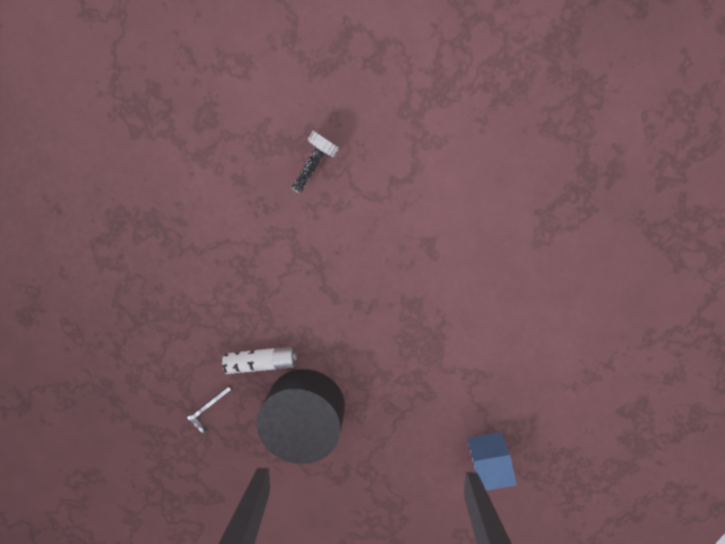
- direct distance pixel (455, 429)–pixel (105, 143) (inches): 12.3
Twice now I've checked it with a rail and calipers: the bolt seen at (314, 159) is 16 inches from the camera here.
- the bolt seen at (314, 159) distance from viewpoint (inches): 16
